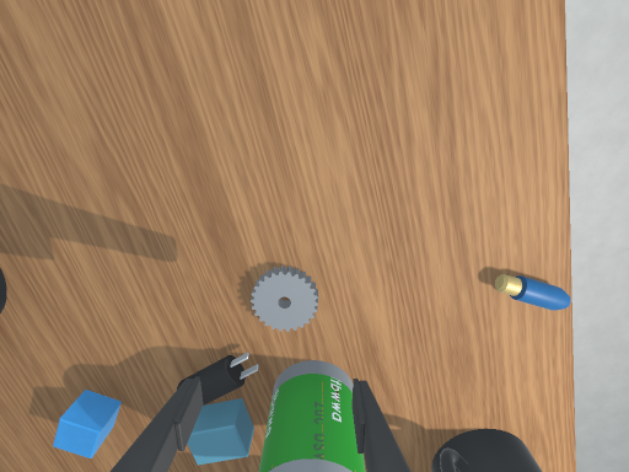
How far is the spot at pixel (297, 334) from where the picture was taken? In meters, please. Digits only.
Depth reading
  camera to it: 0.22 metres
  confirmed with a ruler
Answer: 0.22
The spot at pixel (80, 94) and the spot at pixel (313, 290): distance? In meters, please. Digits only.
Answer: 0.166
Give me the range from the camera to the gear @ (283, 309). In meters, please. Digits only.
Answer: 0.203
